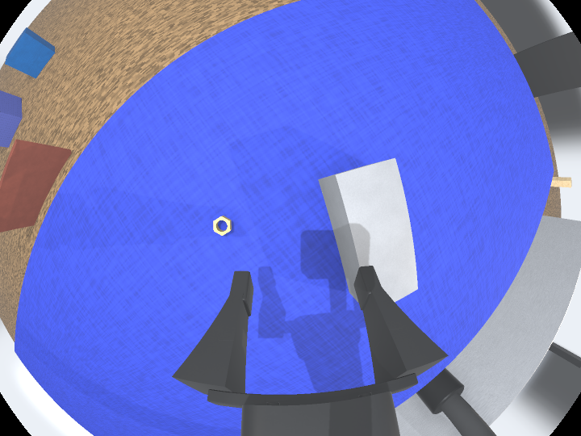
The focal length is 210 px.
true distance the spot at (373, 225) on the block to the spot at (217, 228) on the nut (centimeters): 11.2
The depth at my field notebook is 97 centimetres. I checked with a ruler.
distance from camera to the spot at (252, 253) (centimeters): 16.3
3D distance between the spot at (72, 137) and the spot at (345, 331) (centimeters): 160.6
